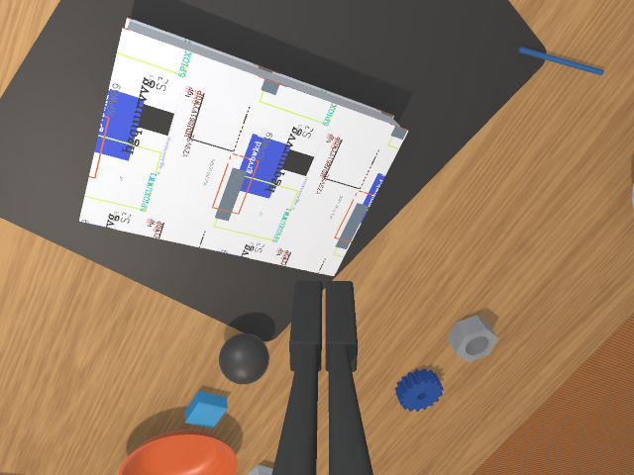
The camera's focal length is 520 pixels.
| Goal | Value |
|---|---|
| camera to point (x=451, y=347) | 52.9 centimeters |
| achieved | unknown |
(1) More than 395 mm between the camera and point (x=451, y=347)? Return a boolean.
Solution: true
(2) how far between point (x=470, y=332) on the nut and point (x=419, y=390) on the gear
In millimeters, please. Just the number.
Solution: 85
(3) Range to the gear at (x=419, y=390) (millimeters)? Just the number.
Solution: 532
